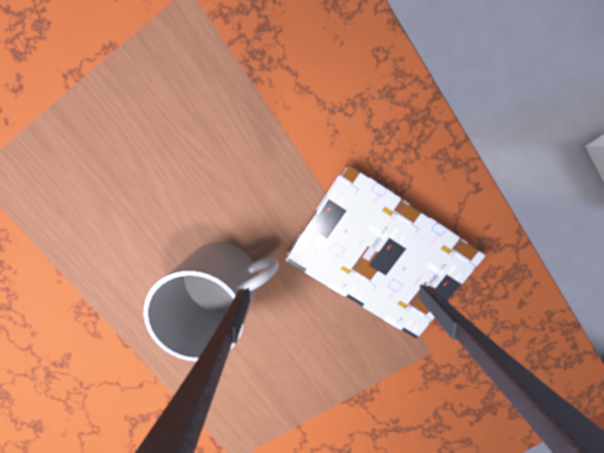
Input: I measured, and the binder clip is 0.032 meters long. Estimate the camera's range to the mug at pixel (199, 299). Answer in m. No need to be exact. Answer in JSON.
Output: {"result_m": 0.35}
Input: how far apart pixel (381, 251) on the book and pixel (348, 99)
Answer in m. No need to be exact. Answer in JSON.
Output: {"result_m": 0.16}
